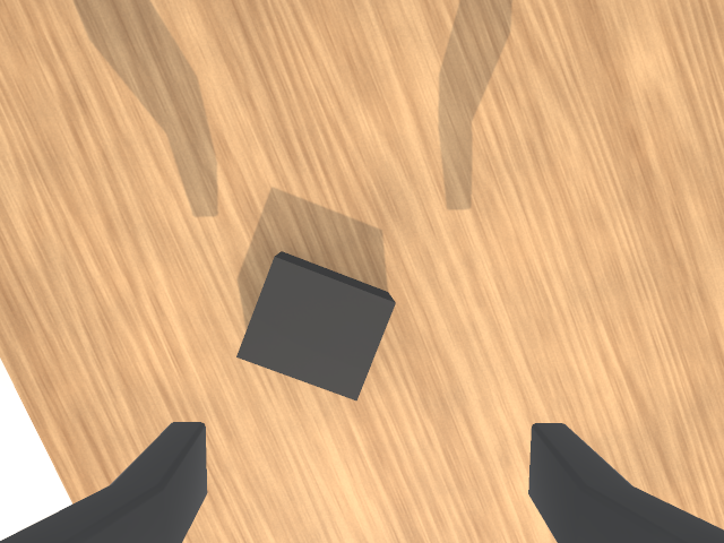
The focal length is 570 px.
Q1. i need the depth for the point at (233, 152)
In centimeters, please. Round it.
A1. 20 centimeters.

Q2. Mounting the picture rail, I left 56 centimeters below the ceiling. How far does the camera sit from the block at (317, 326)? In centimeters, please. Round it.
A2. 18 centimeters.

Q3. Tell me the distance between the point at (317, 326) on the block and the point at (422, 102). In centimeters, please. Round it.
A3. 9 centimeters.

